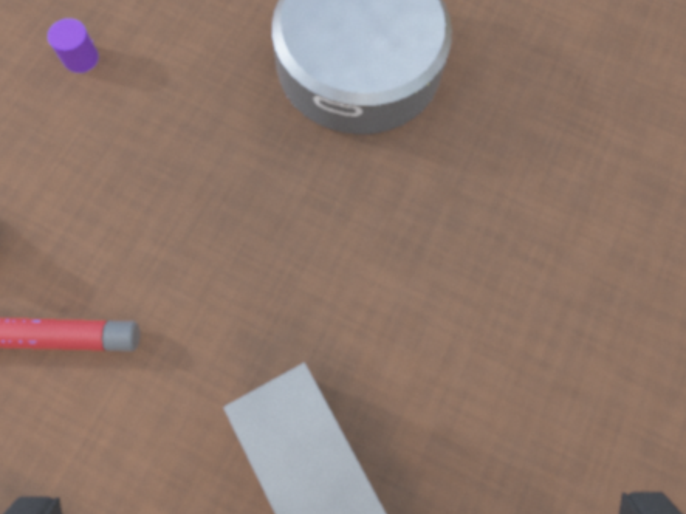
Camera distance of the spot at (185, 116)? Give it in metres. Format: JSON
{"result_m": 0.319}
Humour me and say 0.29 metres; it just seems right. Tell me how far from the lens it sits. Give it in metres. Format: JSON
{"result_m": 0.319}
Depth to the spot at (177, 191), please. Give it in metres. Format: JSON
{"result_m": 0.306}
